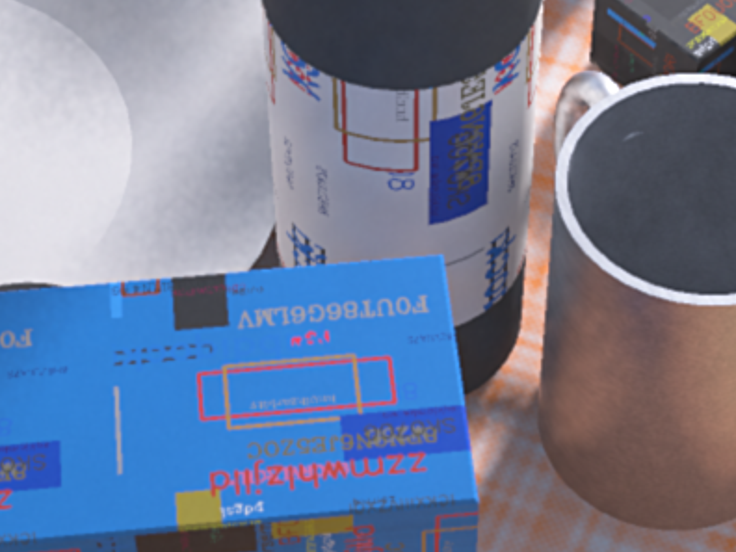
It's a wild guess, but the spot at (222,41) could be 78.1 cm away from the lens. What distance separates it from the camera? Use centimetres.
83.8 cm

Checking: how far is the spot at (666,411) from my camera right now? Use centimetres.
69.3 cm

